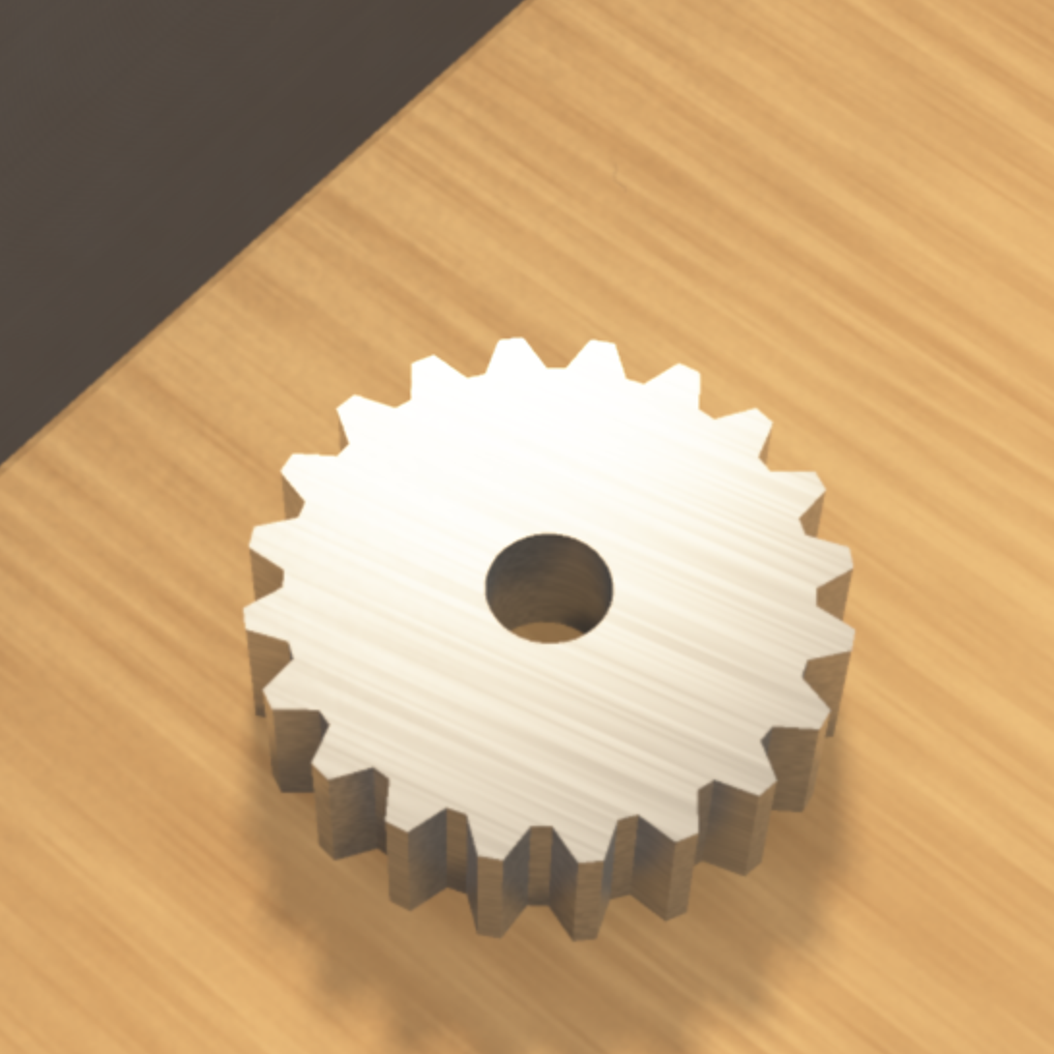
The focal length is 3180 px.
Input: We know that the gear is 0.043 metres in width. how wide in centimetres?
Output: 4.3 cm
